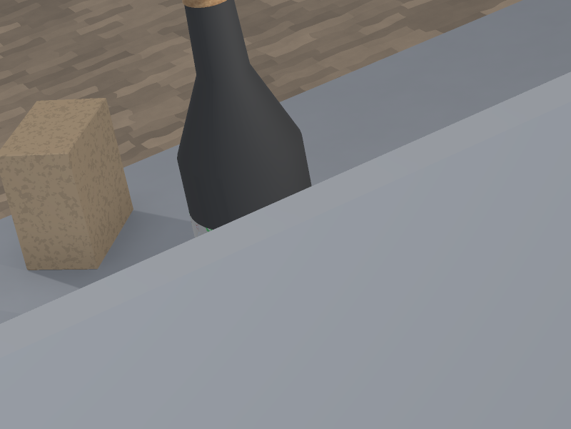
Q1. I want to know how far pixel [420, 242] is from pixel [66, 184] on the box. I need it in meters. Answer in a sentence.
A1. They're about 0.697 meters apart.

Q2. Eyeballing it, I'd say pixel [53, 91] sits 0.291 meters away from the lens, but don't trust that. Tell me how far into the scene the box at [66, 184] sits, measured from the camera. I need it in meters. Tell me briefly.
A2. 1.361 meters from the camera.

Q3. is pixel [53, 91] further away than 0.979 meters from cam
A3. yep

